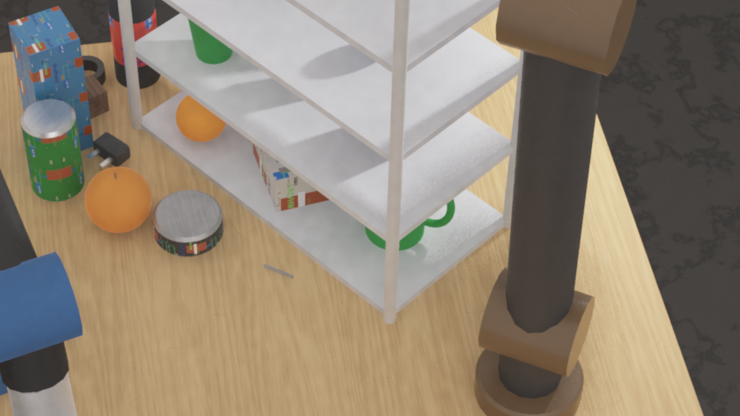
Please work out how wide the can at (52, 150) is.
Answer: 0.06 meters.
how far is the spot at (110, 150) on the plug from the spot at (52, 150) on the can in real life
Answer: 0.11 meters.
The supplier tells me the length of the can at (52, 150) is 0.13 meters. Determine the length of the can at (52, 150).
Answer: 0.13 meters.
